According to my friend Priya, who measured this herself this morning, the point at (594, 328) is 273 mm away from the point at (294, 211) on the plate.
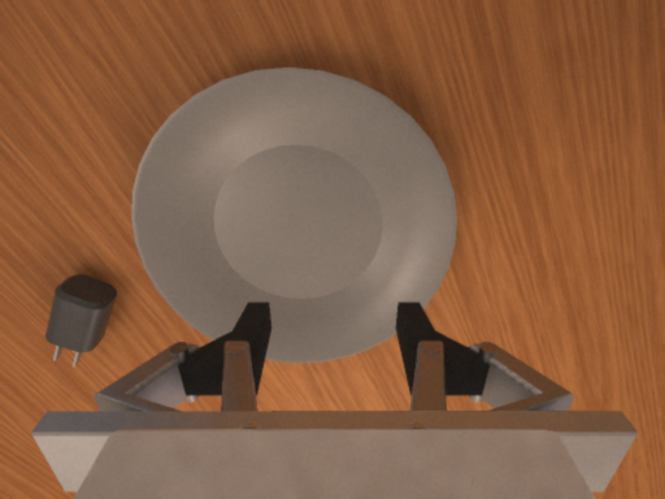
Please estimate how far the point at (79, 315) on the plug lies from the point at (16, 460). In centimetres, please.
25.8
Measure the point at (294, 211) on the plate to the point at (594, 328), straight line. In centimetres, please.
27.3
